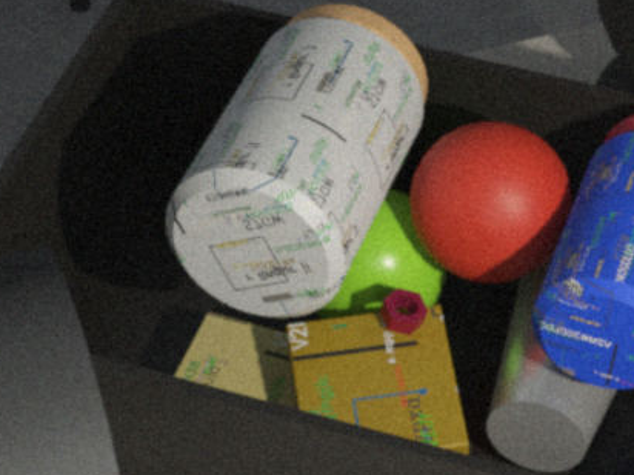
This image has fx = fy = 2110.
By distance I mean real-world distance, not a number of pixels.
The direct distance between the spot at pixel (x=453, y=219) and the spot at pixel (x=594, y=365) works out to 10.1 centimetres.
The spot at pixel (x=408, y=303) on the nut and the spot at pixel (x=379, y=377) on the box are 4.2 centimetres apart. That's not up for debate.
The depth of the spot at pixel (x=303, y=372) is 101.1 centimetres.
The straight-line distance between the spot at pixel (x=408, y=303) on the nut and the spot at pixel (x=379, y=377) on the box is 4.2 centimetres.
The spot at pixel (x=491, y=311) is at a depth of 111.2 centimetres.
